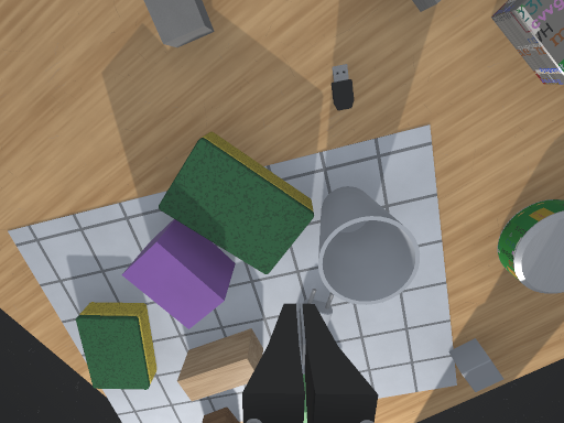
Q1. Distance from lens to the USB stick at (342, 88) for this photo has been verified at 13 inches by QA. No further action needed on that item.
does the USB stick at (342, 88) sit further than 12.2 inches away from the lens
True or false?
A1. True

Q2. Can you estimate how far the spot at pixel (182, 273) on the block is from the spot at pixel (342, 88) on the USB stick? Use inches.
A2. Around 9.3 inches

